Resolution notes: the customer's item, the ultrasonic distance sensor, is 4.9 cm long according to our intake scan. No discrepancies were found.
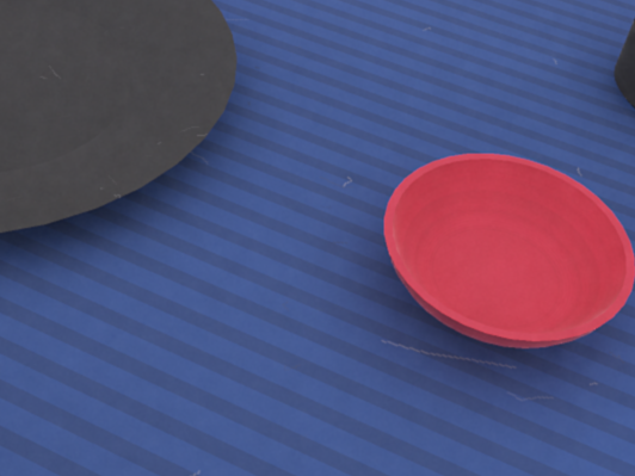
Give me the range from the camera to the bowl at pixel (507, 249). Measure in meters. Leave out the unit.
0.337

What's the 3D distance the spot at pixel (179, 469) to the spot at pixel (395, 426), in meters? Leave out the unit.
0.069

